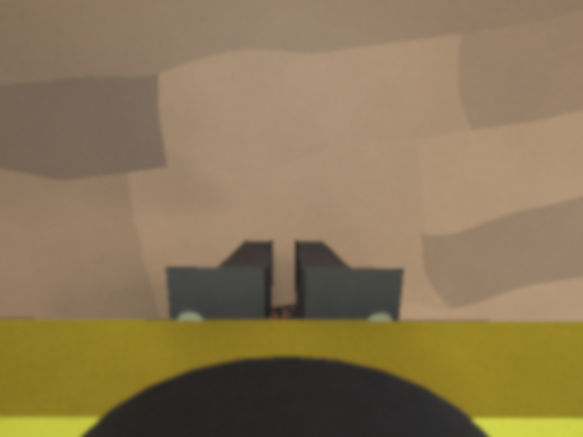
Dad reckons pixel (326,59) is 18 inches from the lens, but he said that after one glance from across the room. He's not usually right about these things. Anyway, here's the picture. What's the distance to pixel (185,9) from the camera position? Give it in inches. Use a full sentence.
Pixel (185,9) is at a depth of 6 inches.

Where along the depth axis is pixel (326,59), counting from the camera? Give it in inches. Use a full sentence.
Relative to the camera, pixel (326,59) sits at a depth of 6 inches.

